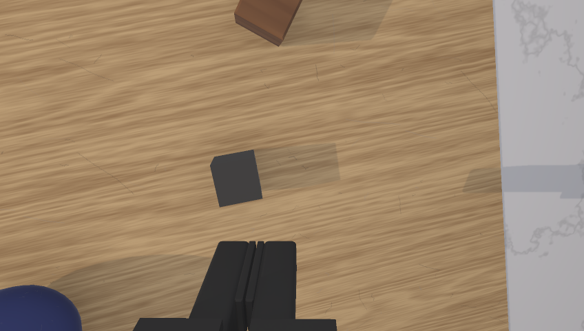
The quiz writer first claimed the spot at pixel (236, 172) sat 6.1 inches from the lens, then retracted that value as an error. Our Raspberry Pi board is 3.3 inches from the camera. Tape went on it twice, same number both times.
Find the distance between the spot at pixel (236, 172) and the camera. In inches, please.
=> 6.6 inches
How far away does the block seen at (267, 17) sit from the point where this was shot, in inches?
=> 5.9 inches
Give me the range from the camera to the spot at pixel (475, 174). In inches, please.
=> 8.2 inches
